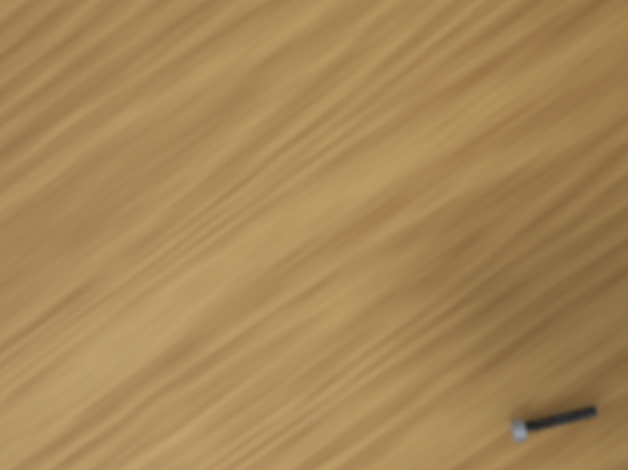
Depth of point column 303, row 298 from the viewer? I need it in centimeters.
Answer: 28.7 cm
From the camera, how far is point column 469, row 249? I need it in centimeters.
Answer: 28.3 cm
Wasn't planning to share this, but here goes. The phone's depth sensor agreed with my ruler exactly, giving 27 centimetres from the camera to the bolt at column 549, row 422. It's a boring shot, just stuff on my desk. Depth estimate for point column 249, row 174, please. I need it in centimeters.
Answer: 27.1 cm
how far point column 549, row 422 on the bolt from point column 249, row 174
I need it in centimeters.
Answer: 10.9 cm
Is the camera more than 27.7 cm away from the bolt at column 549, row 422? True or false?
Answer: False
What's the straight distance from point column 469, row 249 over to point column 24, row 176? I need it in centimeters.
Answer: 12.5 cm
